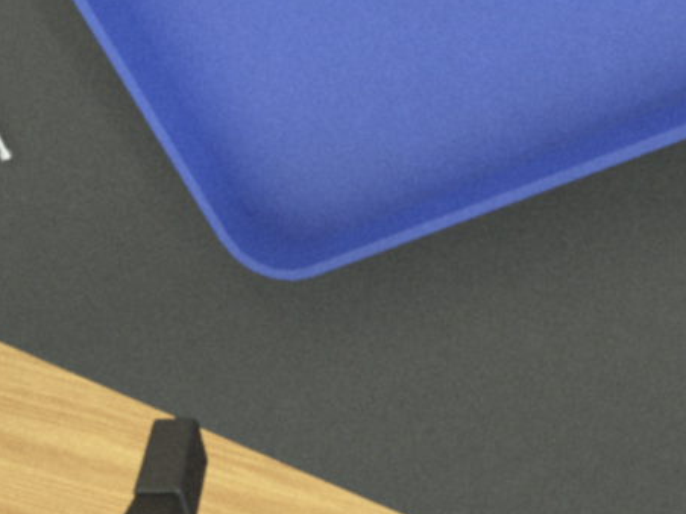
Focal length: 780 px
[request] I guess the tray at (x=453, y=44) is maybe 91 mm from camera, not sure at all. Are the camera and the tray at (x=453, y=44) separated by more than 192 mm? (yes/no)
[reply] Yes.
